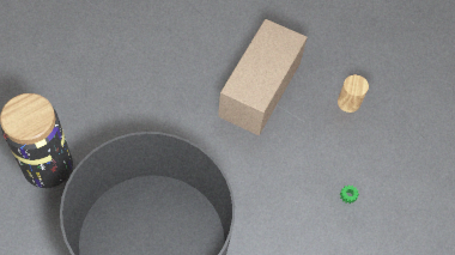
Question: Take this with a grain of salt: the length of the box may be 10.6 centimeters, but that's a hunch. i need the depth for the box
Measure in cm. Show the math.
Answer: Physical span ≈ 14.7 cm
Edge pixels: (234, 124), (288, 29)
Apparent span = √((288 - 234)² + (124 - 29)²) = 109 px
Focal length ≈ 690 px
Distance = focal length × physical span / apparent span = 690 × 14.7 / 109 = 93.1 cm
